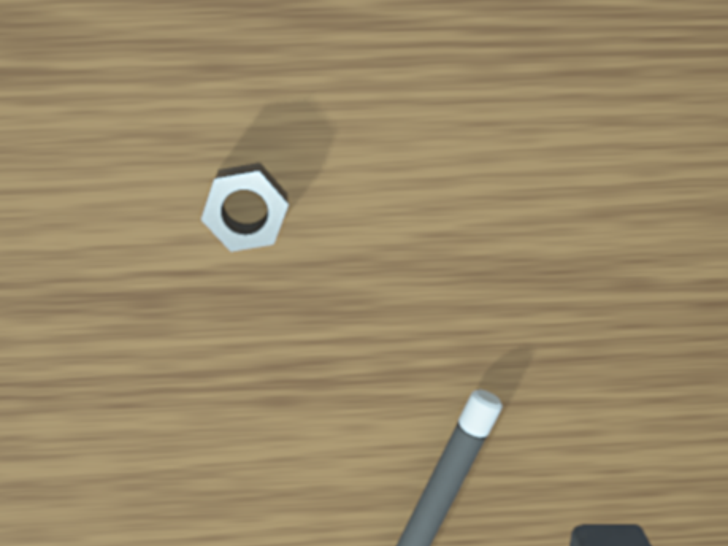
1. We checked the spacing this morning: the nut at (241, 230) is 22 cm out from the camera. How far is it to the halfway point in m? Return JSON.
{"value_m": 0.11}
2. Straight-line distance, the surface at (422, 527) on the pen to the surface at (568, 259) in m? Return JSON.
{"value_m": 0.089}
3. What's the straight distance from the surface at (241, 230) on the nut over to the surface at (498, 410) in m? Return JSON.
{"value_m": 0.087}
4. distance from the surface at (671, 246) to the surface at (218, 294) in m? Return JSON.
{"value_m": 0.123}
